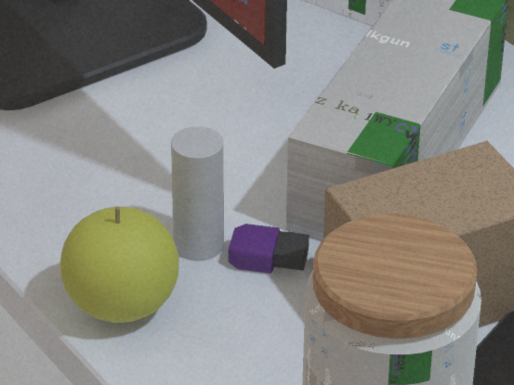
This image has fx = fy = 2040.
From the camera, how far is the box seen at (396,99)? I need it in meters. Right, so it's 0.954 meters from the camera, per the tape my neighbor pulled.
0.954 meters

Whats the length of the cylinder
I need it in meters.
0.064 meters

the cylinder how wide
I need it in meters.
0.023 meters

